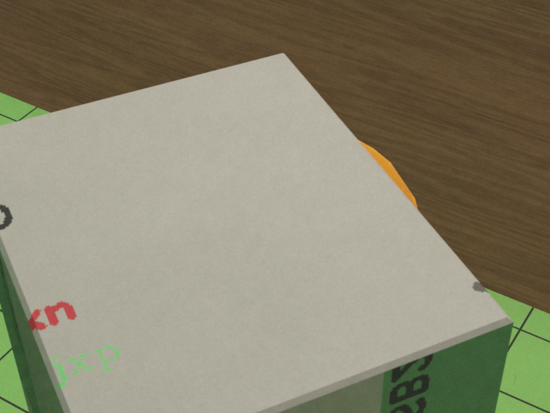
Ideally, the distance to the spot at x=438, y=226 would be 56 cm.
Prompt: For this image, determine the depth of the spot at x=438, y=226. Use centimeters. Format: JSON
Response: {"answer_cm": 54.1}

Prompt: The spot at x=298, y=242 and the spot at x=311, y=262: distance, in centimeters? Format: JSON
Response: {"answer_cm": 0.5}

